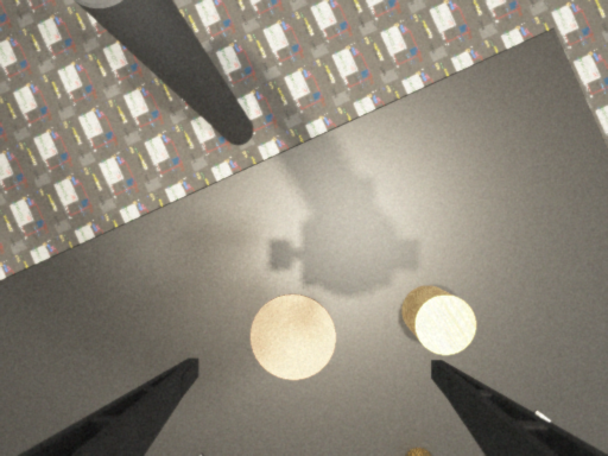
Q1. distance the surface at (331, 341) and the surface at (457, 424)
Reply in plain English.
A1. 16.2 cm

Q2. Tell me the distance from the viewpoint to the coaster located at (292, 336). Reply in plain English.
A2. Roughly 37 cm.

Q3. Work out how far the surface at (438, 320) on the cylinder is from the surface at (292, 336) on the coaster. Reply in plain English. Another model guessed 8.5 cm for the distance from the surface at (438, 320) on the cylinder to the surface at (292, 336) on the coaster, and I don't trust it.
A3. Approximately 15 cm.

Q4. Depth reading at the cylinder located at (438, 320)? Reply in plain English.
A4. It's about 31.7 cm away.

